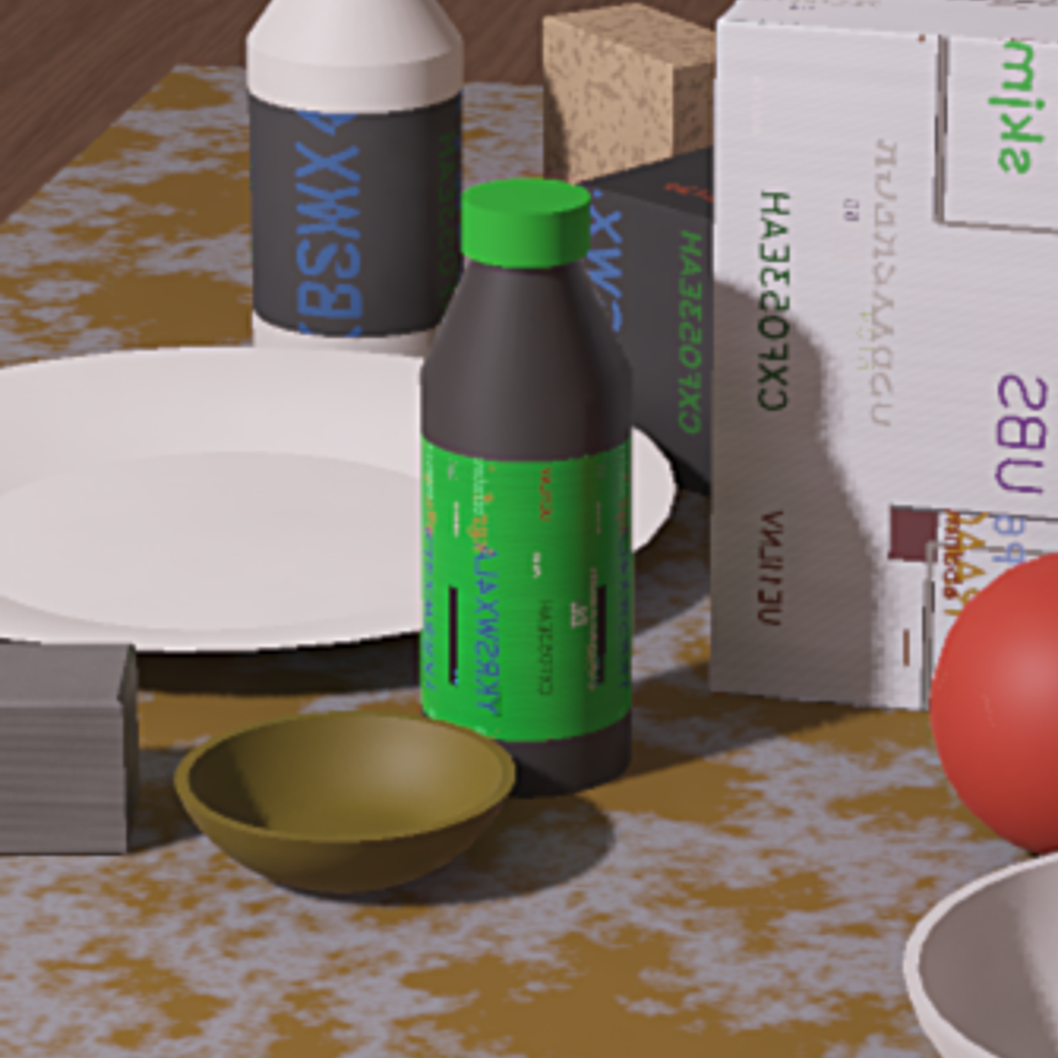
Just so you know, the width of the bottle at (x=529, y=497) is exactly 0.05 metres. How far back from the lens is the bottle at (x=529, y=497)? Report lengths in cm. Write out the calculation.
Real span = 5.0 cm (given)
Edges: (421, 489), (633, 489)
Apparent span = 633 - 421 = 212 px
Focal length ≈ 4970 px
Depth = focal length · real span / apparent span = 4970 · 5.0 / 212 = 117.2 cm
